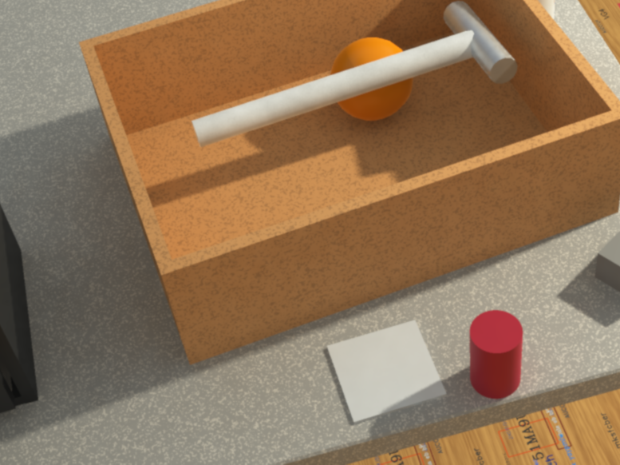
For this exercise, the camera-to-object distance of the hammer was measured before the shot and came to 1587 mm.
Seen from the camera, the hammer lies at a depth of 1587 mm.
